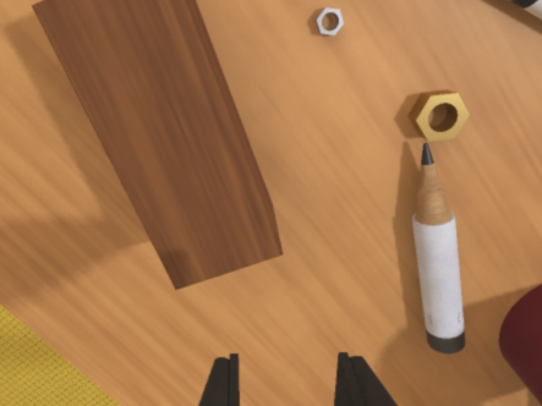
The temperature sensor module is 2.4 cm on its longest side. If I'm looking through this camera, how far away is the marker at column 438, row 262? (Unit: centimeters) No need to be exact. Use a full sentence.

The marker at column 438, row 262 has a depth from the camera of 21 cm.

